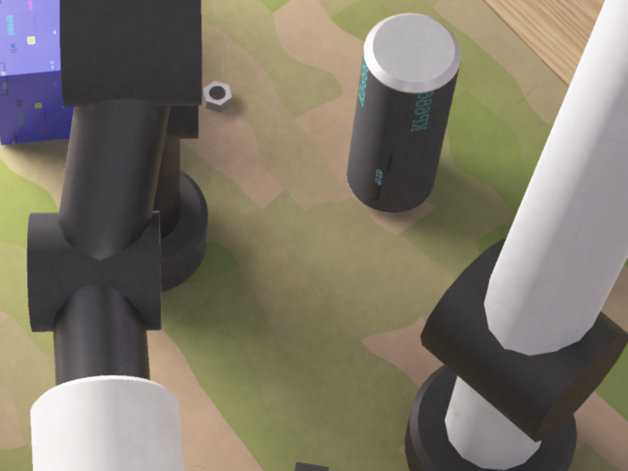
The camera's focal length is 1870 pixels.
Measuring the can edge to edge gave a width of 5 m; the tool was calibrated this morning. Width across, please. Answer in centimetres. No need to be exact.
It looks closer to 5 centimetres, so I'd double-check that 5 m.
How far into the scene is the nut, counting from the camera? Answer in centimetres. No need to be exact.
About 116 centimetres.
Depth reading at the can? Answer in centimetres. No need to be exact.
About 102 centimetres.
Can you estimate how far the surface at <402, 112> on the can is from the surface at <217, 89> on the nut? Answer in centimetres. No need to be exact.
About 17 centimetres.
